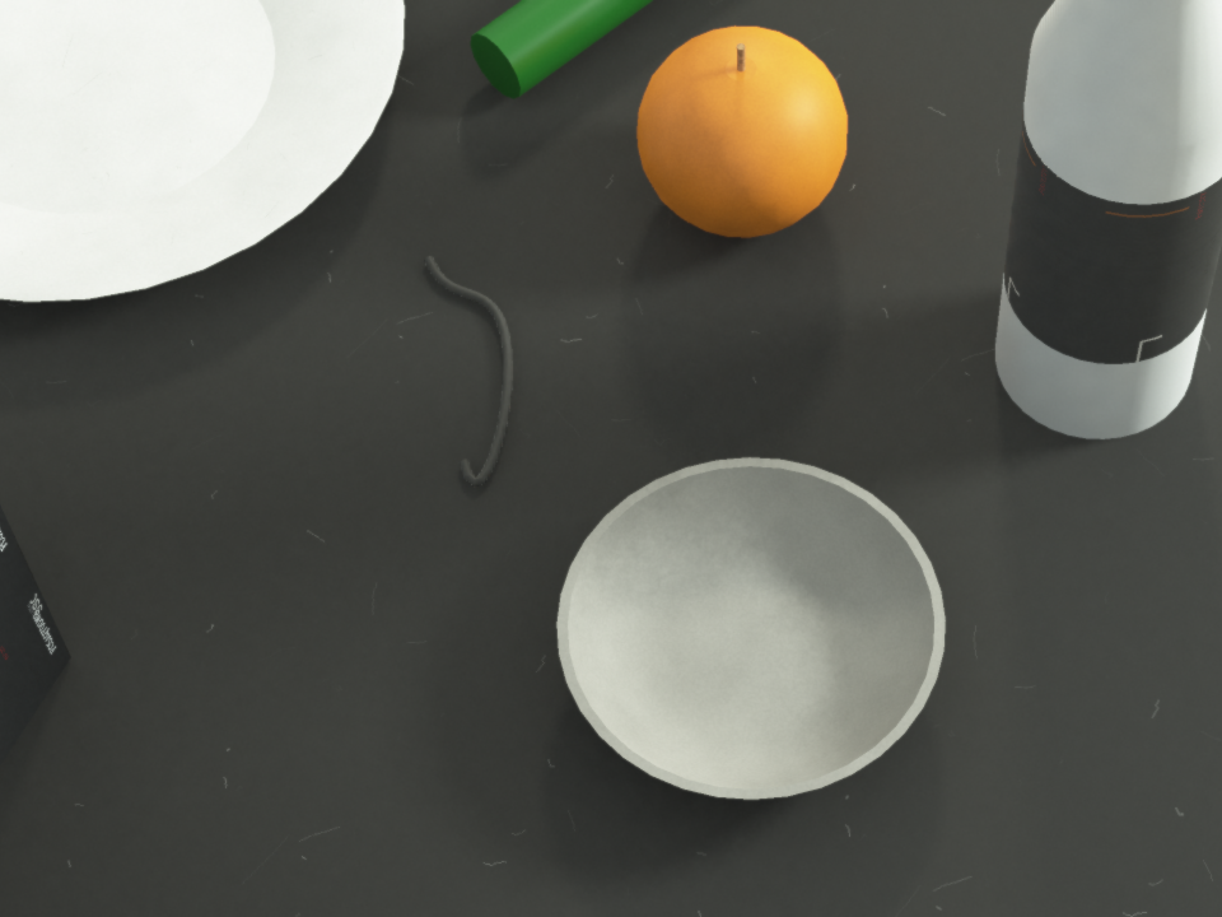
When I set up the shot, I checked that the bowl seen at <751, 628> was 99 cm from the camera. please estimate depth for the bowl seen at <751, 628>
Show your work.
Distance = 99.0 cm, as given
Answer: 99.0 cm
